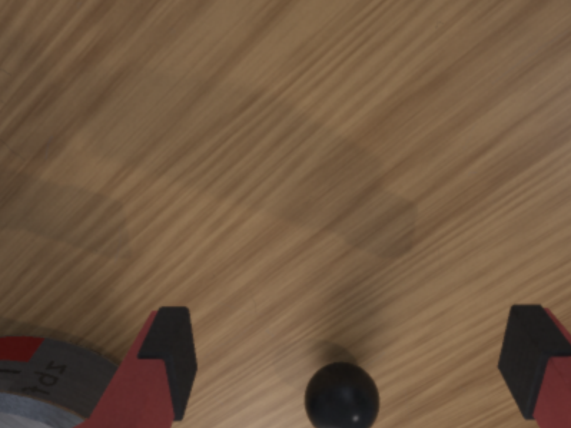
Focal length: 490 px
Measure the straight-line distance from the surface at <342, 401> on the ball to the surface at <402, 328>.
3.4 cm.
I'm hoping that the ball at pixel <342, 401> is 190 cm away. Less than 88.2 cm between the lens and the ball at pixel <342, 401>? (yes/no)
Yes.
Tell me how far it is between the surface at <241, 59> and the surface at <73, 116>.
5.1 cm.
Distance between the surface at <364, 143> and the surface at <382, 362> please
8.5 cm.
